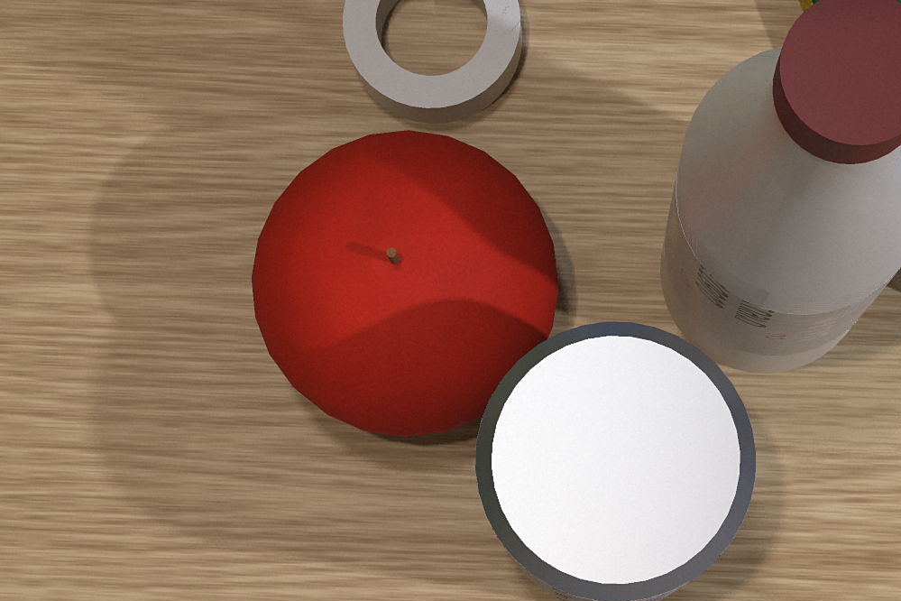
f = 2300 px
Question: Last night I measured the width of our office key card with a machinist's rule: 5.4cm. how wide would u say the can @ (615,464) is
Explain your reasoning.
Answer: Depth ≈ 53.7 cm
Endpoints: (506, 549), (724, 374)
Size in pixels = sqrt((724 - 506)^2 + (549 - 374)^2) = 280 px
Real size = depth * size in pixels / focal length = 53.7 * 280 / 2300 = 6.5 cm
